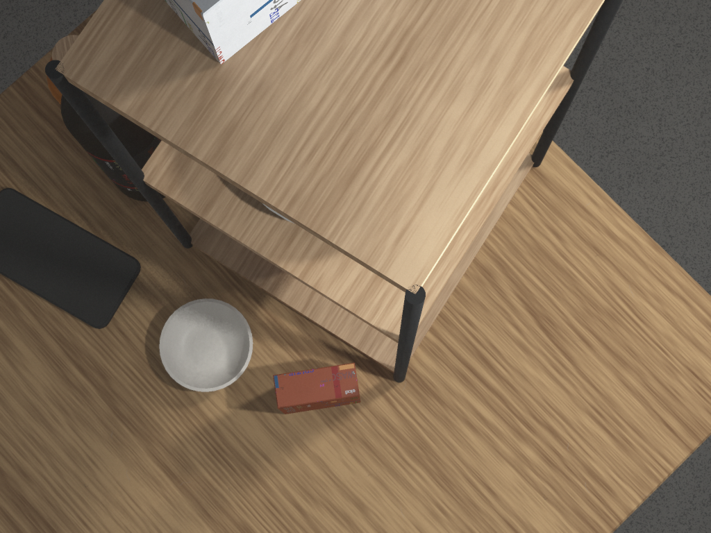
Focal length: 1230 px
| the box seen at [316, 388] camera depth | 106 centimetres. |
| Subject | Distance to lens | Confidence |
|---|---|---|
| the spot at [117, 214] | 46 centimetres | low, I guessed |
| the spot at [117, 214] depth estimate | 118 centimetres. |
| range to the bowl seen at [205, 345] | 115 centimetres. |
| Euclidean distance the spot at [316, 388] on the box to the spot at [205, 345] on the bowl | 14 centimetres. |
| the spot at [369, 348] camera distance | 113 centimetres. |
